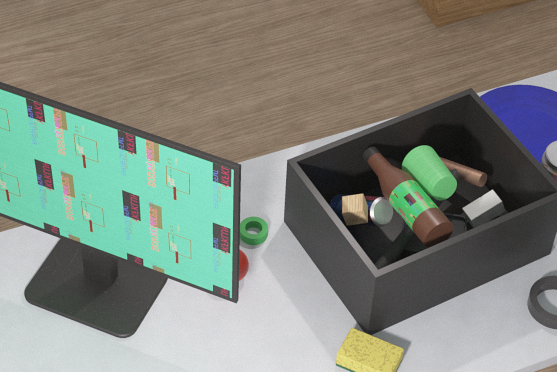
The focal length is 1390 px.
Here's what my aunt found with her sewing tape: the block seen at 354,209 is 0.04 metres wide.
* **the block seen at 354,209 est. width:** 0.04 metres
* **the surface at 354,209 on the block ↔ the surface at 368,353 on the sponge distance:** 0.23 metres
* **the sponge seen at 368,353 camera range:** 2.13 metres
